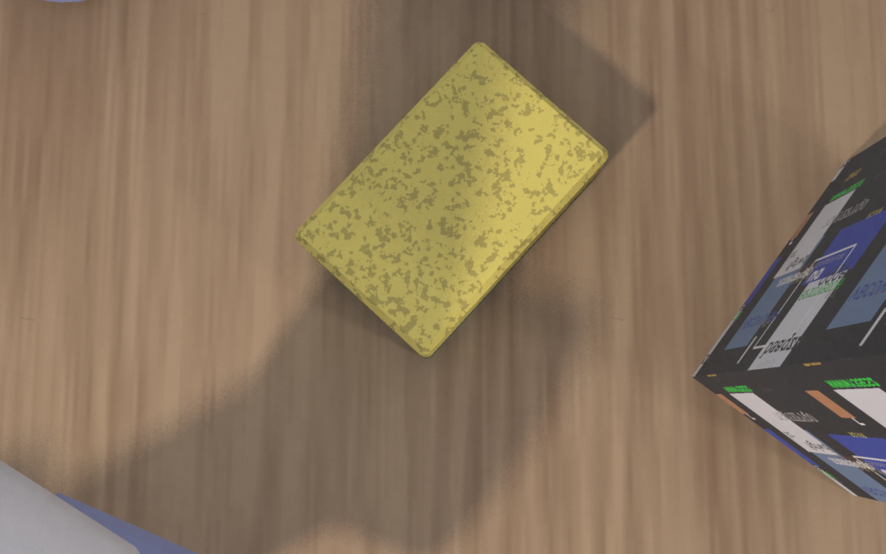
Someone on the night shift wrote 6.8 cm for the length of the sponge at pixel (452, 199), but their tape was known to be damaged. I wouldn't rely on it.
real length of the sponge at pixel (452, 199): 8.6 cm
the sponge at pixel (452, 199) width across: 5.7 cm
